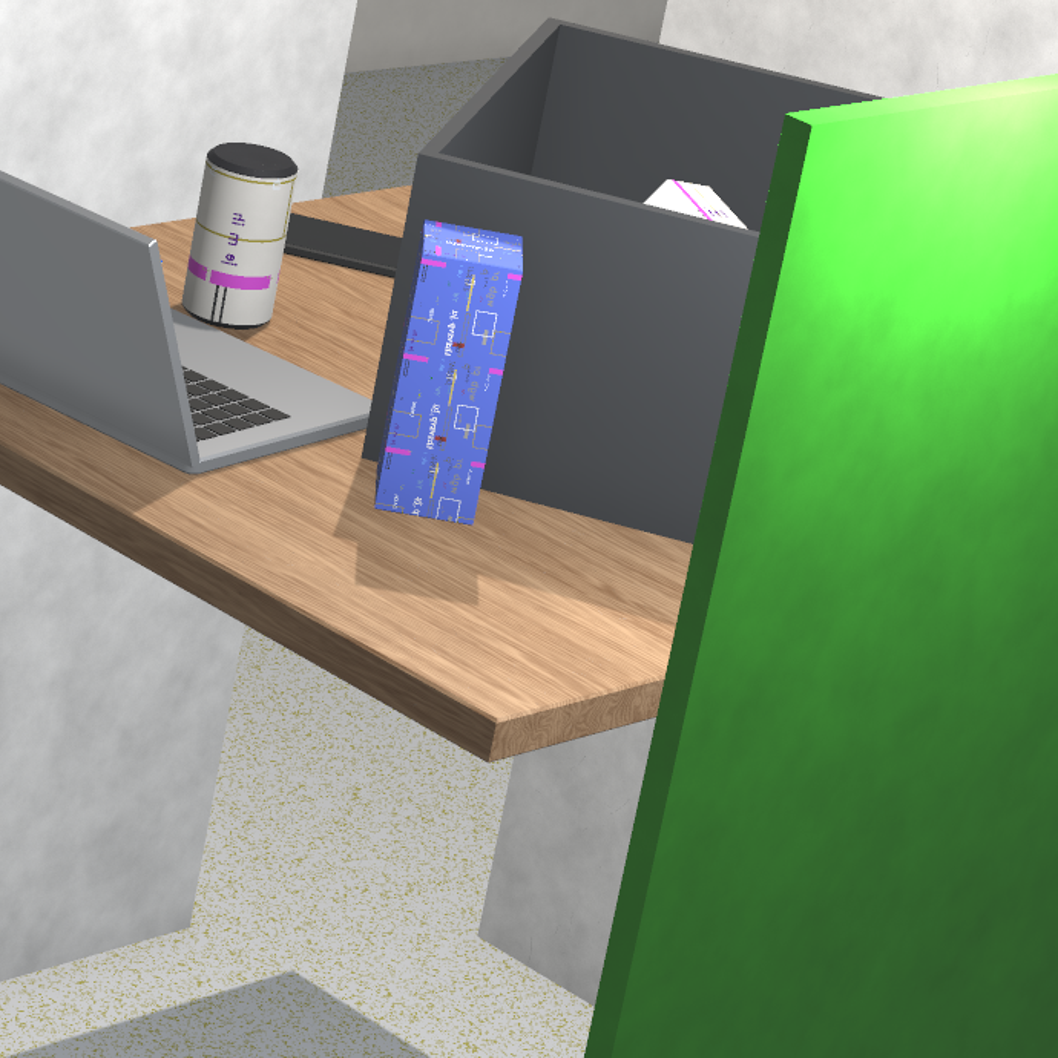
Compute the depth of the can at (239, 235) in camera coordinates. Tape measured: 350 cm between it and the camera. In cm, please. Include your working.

Depth = 350.0 cm (your figure)
There's nothing to calculate: the depth is 350.0 cm.
